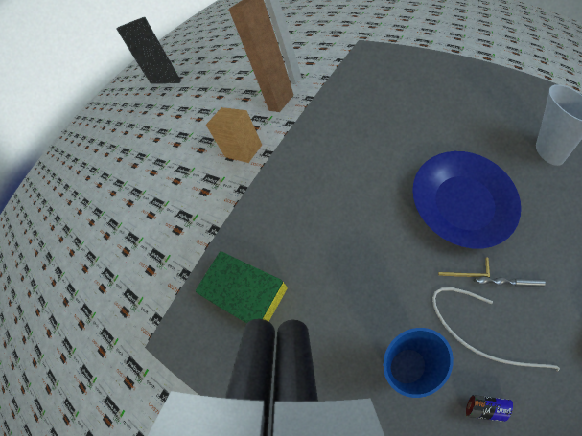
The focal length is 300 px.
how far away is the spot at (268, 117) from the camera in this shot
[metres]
1.893 meters
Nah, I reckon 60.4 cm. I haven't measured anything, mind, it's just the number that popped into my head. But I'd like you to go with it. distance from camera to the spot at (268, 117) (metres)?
1.893 meters
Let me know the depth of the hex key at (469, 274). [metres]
0.32 meters
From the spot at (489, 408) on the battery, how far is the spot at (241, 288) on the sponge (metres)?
0.329 meters
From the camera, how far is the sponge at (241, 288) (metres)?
0.363 meters
